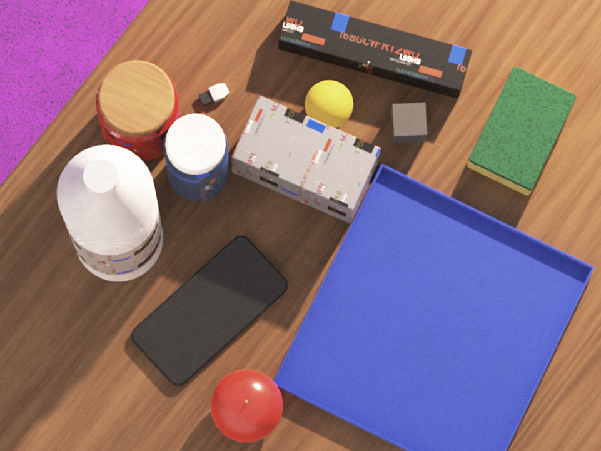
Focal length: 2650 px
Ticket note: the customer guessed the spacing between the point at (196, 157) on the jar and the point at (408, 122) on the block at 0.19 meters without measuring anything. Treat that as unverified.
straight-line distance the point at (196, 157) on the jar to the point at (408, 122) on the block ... 0.24 meters
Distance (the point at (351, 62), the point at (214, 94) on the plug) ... 0.14 meters
